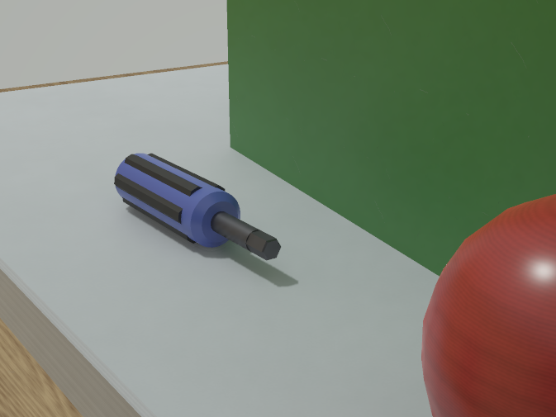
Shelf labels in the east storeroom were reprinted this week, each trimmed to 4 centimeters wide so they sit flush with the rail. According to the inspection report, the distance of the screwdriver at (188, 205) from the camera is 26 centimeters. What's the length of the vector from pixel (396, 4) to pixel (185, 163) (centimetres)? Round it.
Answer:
It comes to 13 centimeters.
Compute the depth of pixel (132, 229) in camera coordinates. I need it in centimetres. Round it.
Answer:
The depth is 28 centimeters.
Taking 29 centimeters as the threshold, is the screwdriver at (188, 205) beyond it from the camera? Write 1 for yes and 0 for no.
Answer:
0
